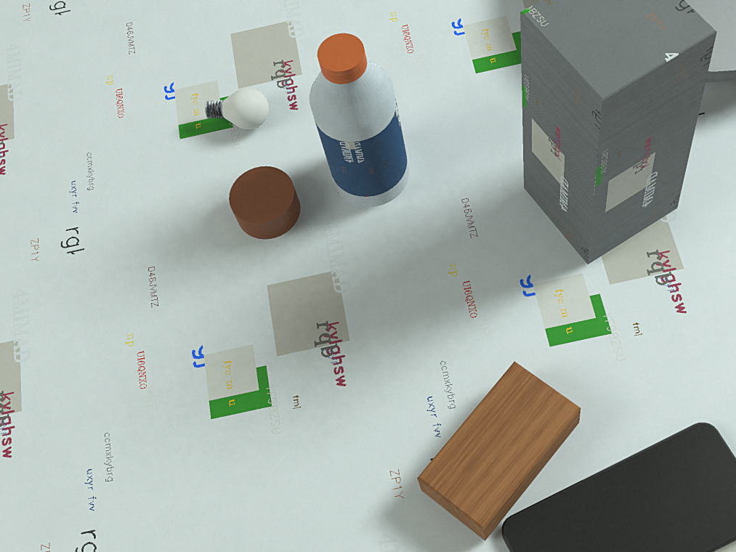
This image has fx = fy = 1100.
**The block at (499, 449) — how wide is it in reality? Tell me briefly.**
55 mm or so.

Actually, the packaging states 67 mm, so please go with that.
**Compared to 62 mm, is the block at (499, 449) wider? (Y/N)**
Y

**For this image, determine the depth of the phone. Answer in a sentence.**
That's 822 mm.

